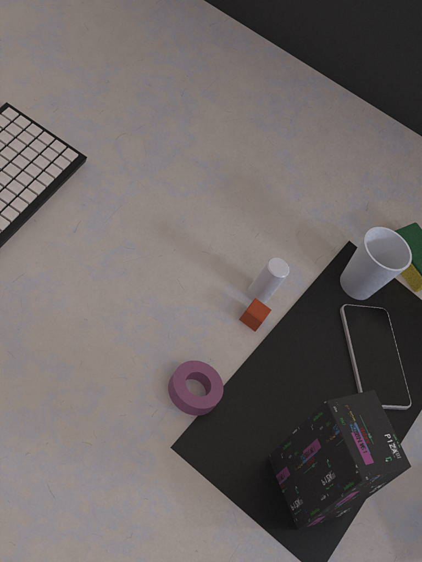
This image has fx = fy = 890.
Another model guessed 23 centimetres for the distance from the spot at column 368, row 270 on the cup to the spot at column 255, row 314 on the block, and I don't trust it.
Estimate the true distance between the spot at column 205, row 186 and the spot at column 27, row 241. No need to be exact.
The segment joining the spot at column 205, row 186 and the spot at column 27, row 241 has a length of 28 centimetres.
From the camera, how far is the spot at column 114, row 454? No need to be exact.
Seen from the camera, the spot at column 114, row 454 lies at a depth of 97 centimetres.
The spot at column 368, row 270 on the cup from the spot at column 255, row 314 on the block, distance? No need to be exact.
As the crow flies, the spot at column 368, row 270 on the cup to the spot at column 255, row 314 on the block is 17 centimetres.
